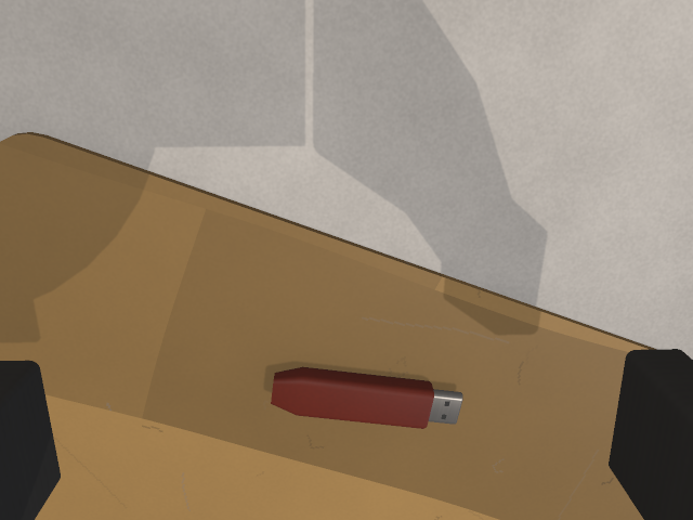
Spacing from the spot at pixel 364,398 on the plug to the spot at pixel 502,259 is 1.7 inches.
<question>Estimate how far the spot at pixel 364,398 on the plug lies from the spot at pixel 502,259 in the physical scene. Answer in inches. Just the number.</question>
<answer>1.7</answer>
